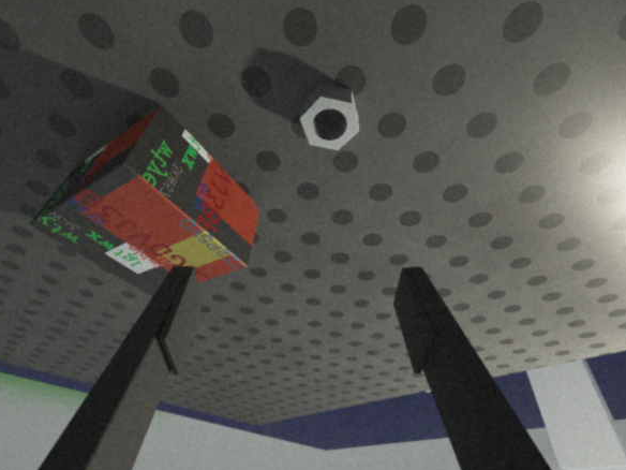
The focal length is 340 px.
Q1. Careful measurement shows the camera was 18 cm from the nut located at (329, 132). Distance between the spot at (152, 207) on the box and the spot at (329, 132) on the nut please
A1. 9.8 cm

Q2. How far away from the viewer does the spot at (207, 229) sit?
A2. 17.9 cm

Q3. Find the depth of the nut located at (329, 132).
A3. 18 cm

